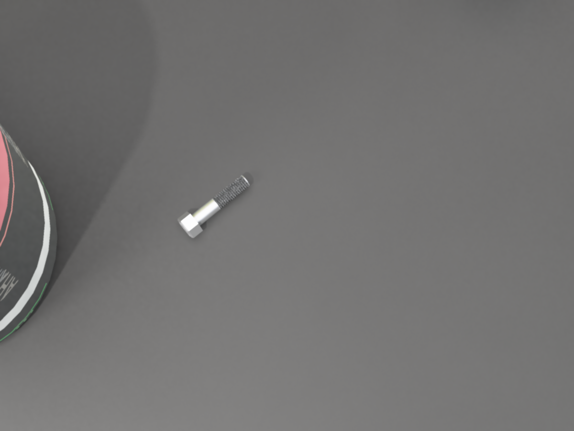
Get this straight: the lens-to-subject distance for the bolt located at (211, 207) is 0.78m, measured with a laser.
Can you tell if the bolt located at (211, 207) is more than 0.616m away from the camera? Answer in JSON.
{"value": true}
